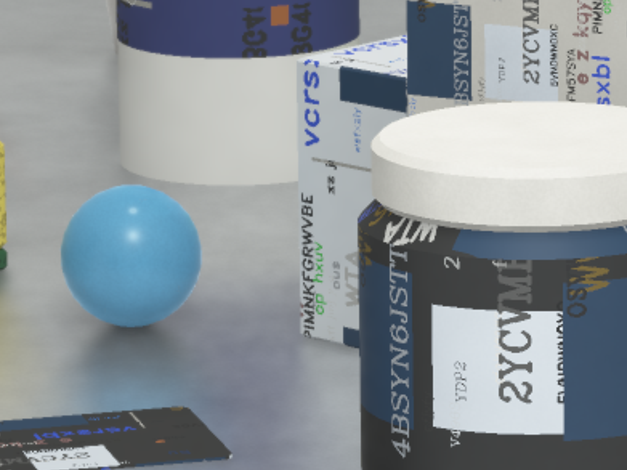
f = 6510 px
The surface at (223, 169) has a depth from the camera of 2.01 metres.
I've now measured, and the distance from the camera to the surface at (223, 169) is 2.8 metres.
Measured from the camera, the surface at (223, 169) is 2.8 metres away.
